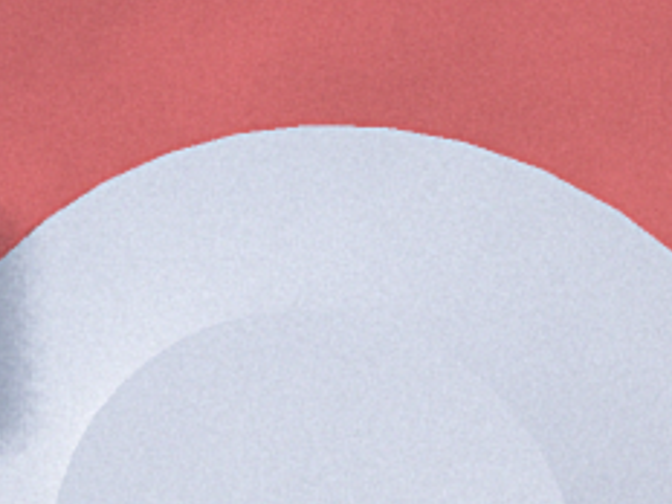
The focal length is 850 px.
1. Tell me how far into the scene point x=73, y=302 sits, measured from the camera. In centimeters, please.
21.5 centimetres.
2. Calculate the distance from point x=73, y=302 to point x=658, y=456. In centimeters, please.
13.7 centimetres.
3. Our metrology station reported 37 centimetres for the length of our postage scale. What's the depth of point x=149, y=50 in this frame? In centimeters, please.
25.7 centimetres.
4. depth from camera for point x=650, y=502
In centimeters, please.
19.8 centimetres.
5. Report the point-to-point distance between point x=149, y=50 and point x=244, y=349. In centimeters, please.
9.9 centimetres.
